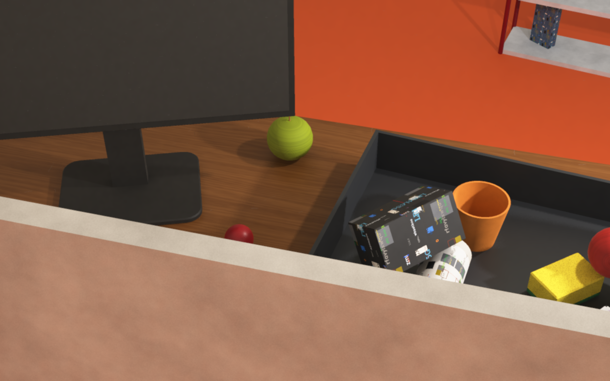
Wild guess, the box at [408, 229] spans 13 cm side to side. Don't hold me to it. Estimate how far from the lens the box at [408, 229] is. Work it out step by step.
Physical size ≈ 9.4 cm
Endpoints: (393, 200), (423, 260)
Apparent size = √((423 - 393)² + (260 - 200)²) = 67 px
Focal length ≈ 880 px
Distance from the camera = focal length × physical size / apparent size = 880 × 9.4 / 67 = 123.5 cm
